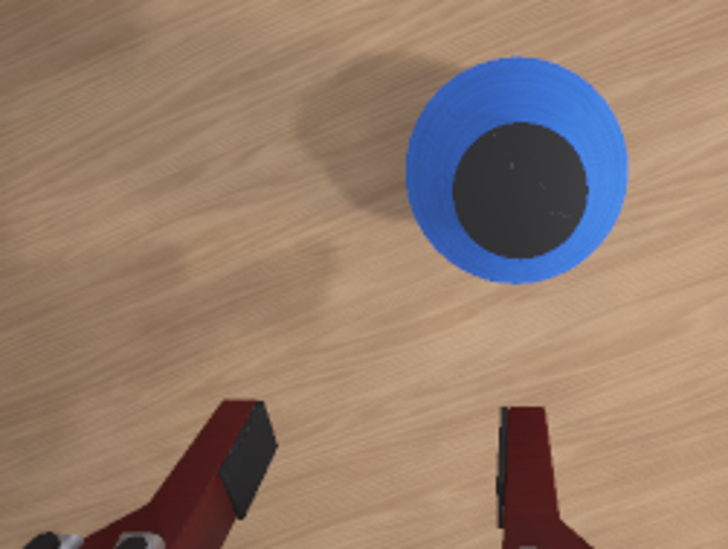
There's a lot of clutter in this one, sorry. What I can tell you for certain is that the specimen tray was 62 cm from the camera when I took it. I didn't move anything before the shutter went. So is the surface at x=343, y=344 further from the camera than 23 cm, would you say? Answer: yes
